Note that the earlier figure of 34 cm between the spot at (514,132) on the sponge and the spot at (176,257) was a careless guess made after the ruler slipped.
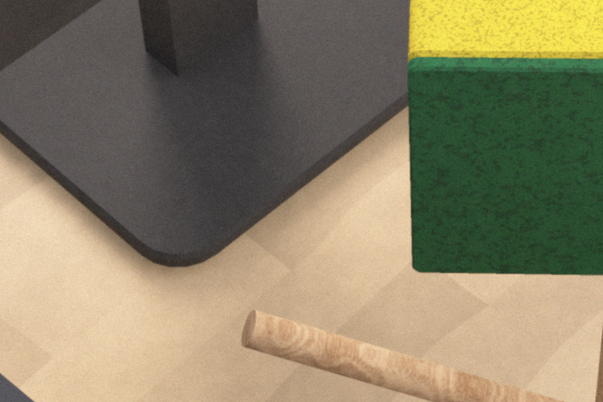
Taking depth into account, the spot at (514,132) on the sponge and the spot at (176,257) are 36 cm apart.
